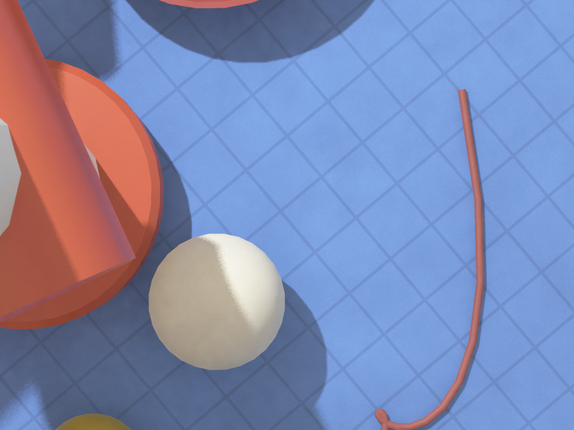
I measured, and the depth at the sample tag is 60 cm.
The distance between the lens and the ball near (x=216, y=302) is 65 cm.
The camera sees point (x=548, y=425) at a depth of 72 cm.
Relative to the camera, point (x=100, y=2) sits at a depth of 72 cm.
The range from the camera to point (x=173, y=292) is 66 cm.
